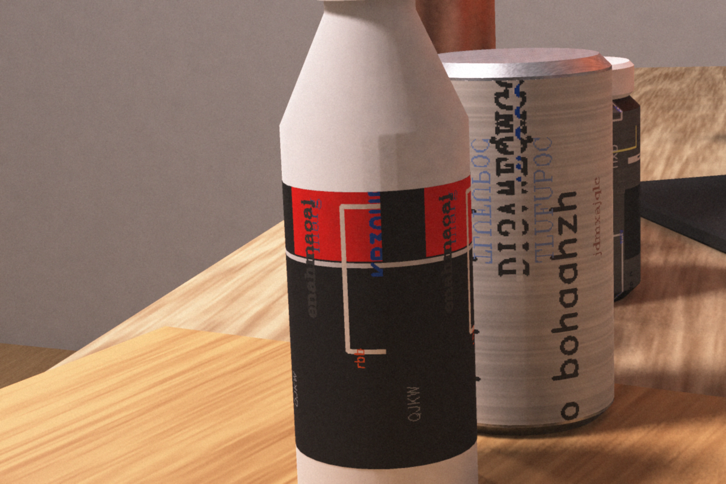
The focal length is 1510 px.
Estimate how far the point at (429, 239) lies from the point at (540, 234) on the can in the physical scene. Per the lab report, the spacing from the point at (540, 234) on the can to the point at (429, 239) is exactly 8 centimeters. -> 8 centimeters
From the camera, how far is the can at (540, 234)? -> 53.5 centimeters
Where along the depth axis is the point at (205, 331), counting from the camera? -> 72.3 centimeters
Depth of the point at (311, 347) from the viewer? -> 48 centimeters
